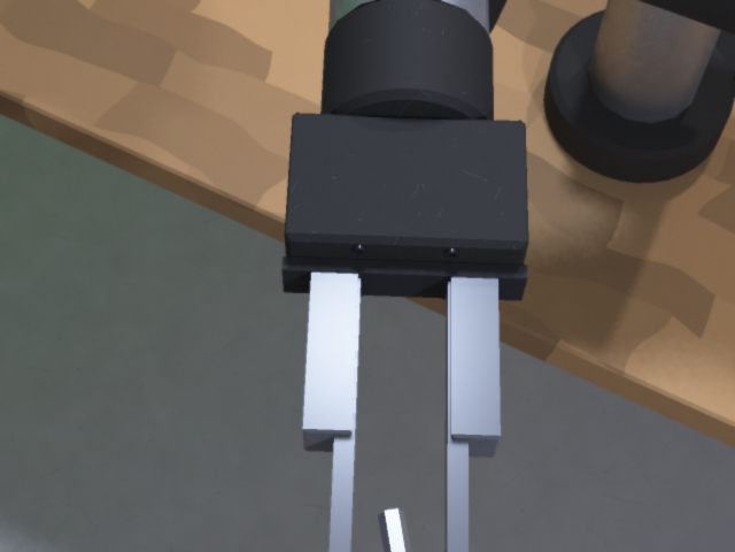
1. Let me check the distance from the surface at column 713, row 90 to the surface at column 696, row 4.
My estimate is 14.2 centimeters.
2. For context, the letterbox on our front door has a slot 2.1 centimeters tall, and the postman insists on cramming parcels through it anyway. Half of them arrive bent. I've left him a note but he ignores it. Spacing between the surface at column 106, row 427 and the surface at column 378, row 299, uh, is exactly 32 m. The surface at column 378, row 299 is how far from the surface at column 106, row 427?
That 32 m doesn't fit this picture. I'd estimate 31.7 centimeters.
